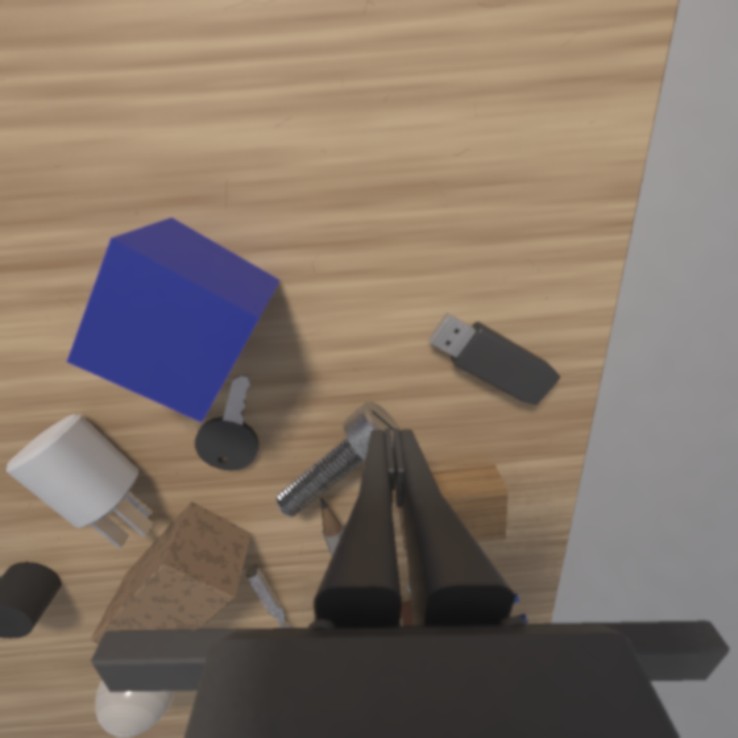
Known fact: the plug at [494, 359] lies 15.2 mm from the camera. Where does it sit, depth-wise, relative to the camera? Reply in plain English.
15.2 mm can't be right. It looks like about 15.2 centimeters.

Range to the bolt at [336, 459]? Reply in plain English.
Approximately 16 centimeters.

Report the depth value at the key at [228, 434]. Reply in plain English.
I'd say 16.8 centimeters.

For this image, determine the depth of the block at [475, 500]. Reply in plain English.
It's 17.1 centimeters away.

